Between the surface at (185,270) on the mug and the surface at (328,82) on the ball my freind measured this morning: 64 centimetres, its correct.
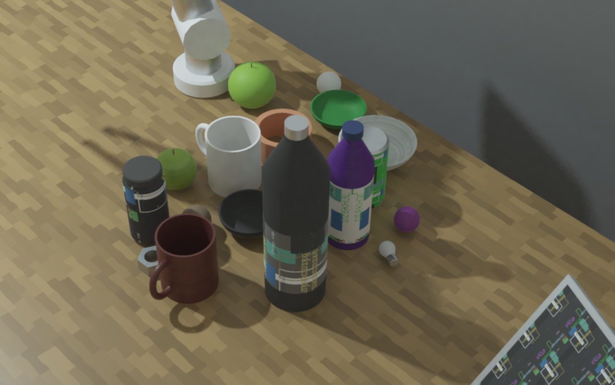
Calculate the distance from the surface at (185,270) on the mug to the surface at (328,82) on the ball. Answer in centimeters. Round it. 64 centimetres
